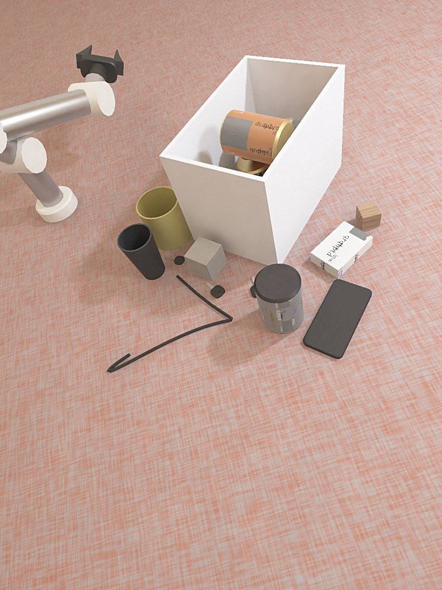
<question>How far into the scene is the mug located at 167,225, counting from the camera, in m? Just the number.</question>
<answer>0.801</answer>
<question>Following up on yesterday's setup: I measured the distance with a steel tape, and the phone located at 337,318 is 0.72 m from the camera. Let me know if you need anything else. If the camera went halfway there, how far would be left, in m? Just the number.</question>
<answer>0.36</answer>
